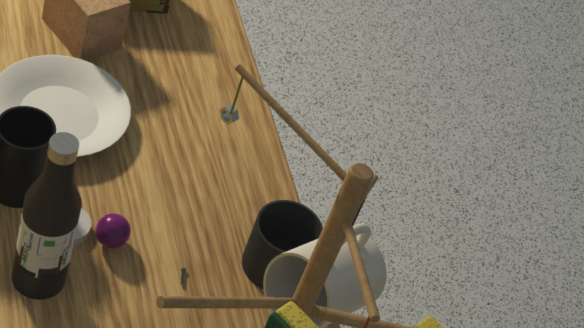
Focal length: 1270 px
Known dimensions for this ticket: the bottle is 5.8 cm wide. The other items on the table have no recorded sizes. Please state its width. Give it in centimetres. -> 5.8 cm
